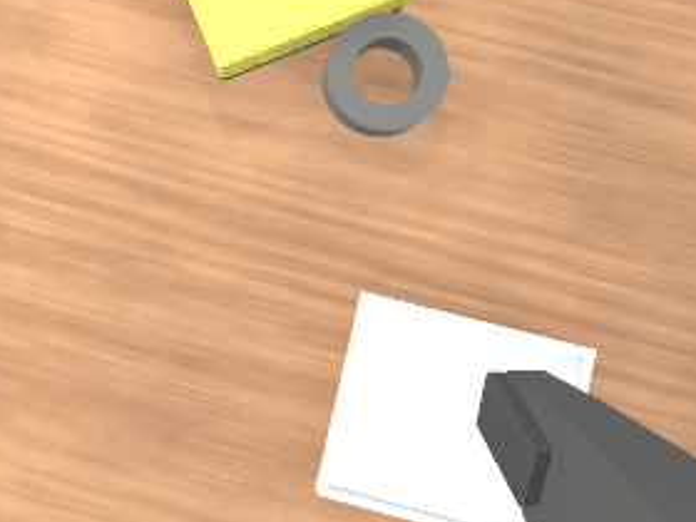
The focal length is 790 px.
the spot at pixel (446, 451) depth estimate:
0.4m.
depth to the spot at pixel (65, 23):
0.37m.
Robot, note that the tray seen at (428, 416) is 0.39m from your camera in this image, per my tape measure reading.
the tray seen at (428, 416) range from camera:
0.39m.
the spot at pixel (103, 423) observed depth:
0.37m.
